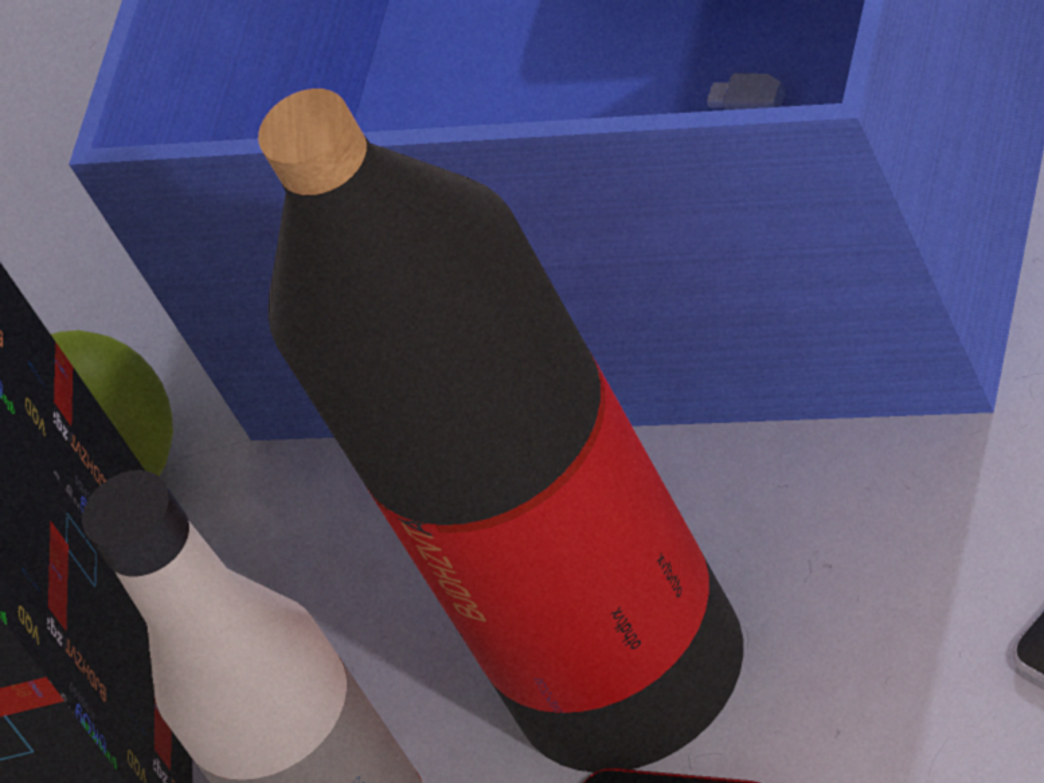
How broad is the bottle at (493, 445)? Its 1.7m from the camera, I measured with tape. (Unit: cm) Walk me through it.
Distance from the camera = 170.0 cm (given)
Edges: (367, 488), (594, 361)
Apparent span = √((594 - 367)² + (488 - 361)²) = 260 px
Focal length ≈ 5010 px
Actual span = distance from the camera · apparent span / focal length = 170.0 · 260 / 5010 = 8.8 cm
